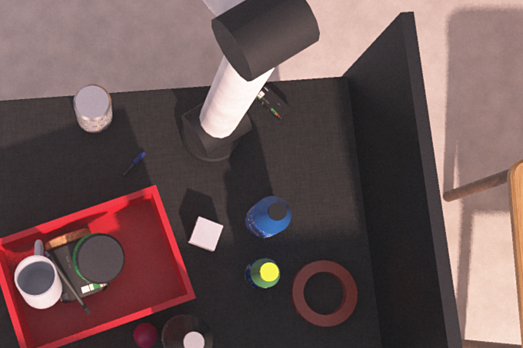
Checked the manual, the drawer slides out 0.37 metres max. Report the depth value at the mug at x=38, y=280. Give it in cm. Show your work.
Physical size ≈ 7.1 cm
Edge pixels: (17, 287), (54, 267)
Size in pixels = √((54 - 17)² + (287 - 267)²) = 42 px
Focal length ≈ 920 px
Distance = focal length · physical size / size in pixels = 920 · 7.1 / 42 = 155.5 cm
